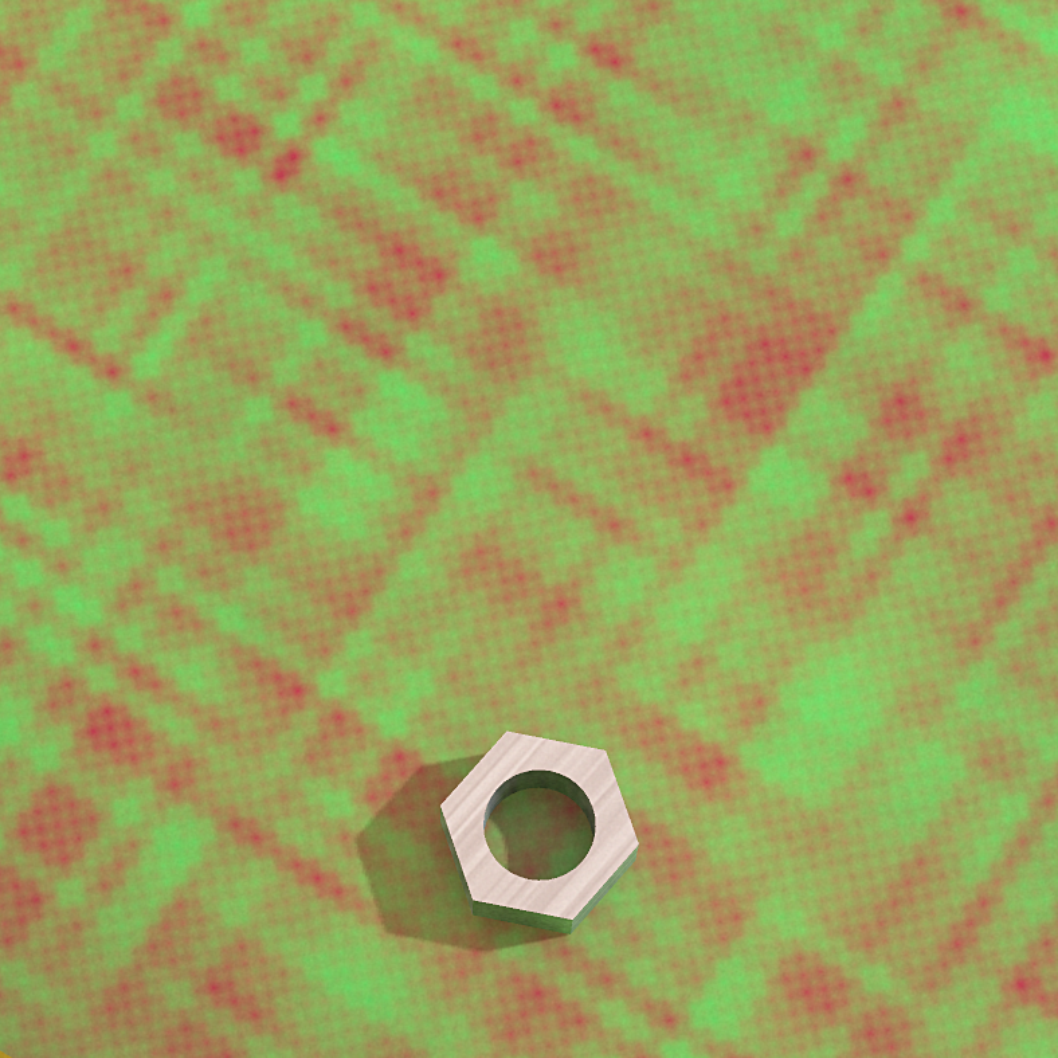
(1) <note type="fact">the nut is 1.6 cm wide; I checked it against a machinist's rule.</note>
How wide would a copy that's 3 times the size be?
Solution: That would be 4.8 cm.
